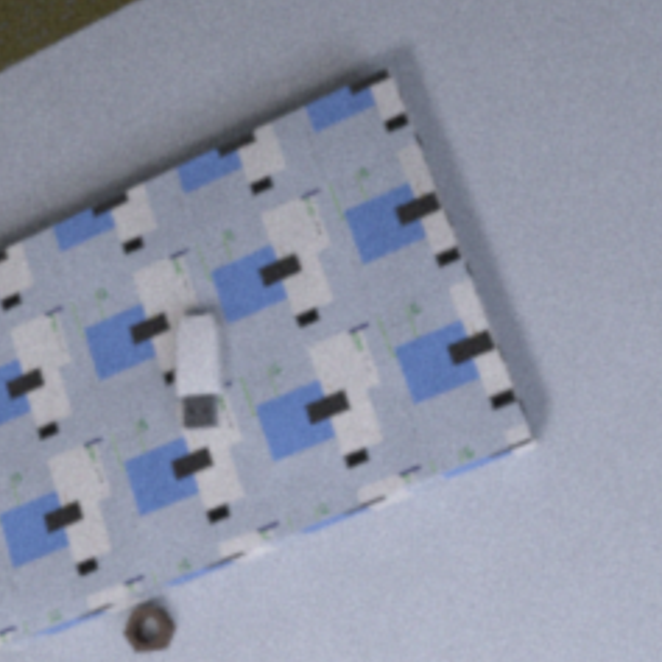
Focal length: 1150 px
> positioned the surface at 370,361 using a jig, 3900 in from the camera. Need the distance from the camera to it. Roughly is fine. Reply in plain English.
That 3900 in doesn't fit this picture. I'd estimate 16 in.
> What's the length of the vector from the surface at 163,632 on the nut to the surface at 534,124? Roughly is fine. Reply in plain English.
Estimated: 9 in.
